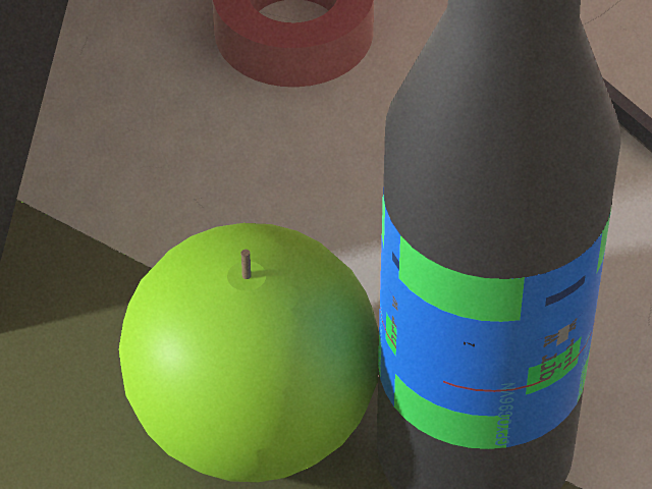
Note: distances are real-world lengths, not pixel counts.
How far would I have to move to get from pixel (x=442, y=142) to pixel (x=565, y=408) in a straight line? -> 11.4 cm
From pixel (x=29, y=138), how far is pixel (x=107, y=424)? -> 12 cm
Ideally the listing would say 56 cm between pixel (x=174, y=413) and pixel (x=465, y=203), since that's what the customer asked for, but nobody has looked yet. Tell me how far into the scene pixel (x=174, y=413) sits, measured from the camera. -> 59.8 cm
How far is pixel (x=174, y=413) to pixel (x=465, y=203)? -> 12.2 cm
